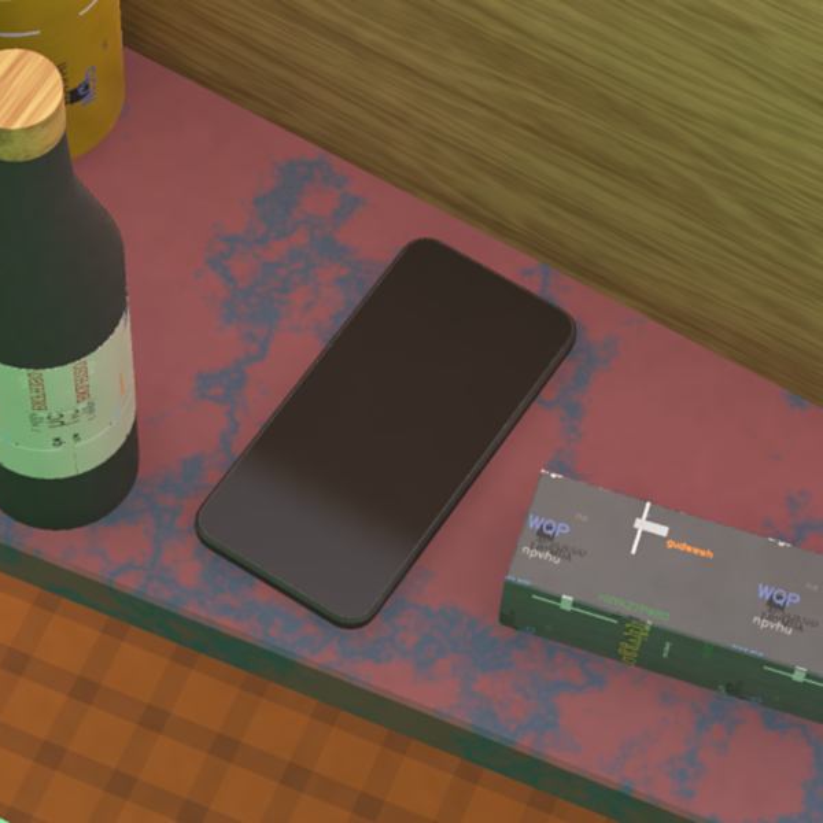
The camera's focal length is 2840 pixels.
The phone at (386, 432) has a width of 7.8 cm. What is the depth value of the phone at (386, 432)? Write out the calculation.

Physical size = 7.8 cm (from the question)
Edges: (306, 370), (468, 490)
Size in pixels = sqrt((468 - 306)^2 + (490 - 370)^2) = 202 px
Distance = focal length * physical size / size in pixels = 2840 * 7.8 / 202 = 109.7 cm
